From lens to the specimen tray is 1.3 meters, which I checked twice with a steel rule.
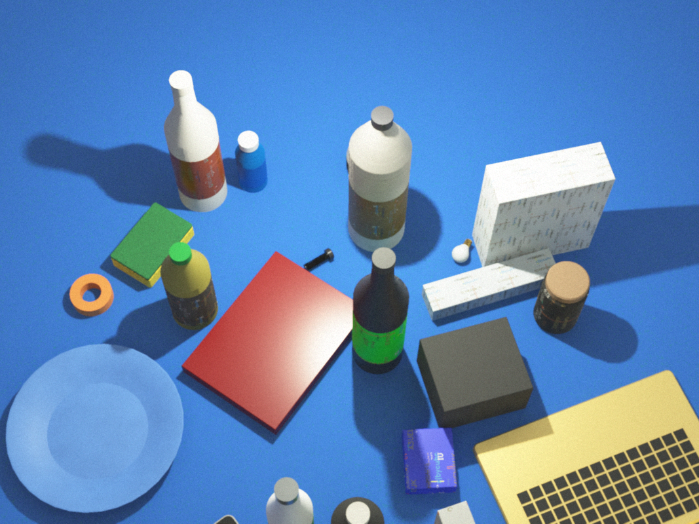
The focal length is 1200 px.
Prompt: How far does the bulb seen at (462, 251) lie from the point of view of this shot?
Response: Maybe 1.8 meters.

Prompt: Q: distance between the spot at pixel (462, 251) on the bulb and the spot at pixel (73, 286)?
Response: ~0.6 meters

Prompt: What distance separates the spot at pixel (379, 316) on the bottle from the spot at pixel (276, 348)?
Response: 0.2 meters or so.

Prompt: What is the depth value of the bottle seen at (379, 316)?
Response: Its depth is about 1.6 meters.

